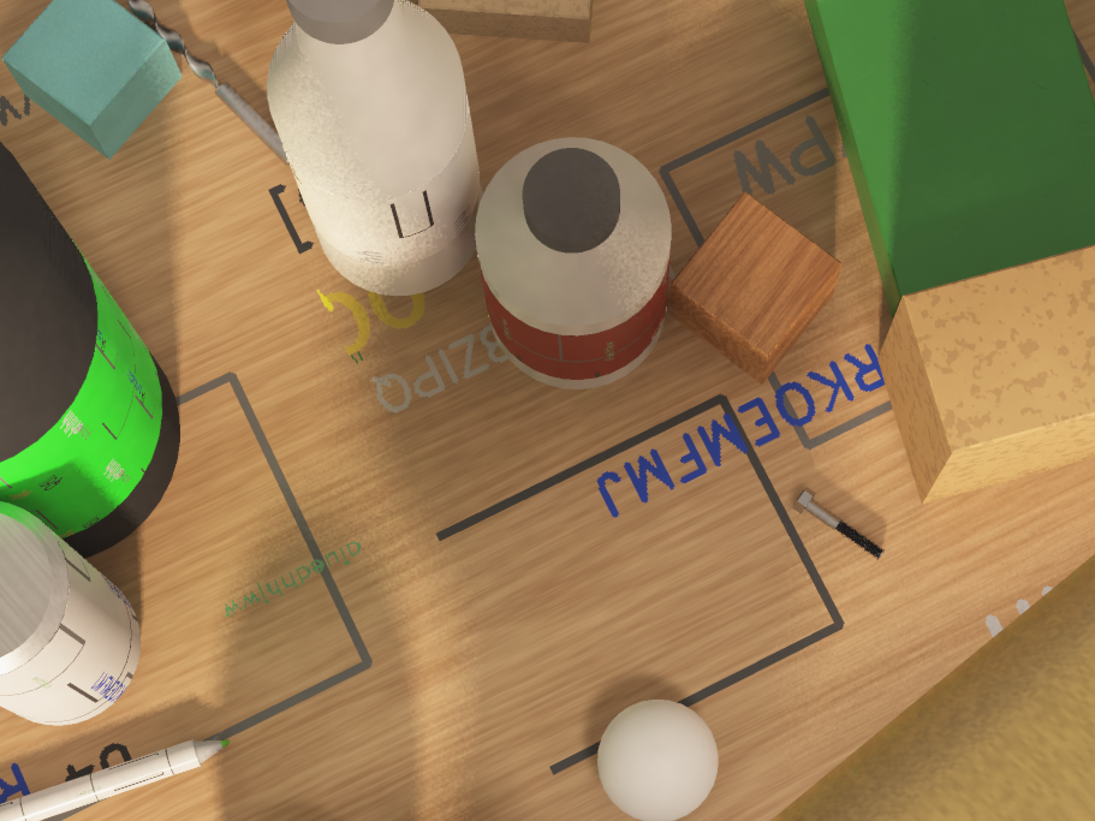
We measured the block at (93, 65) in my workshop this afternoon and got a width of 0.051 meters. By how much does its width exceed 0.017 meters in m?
0.034 meters
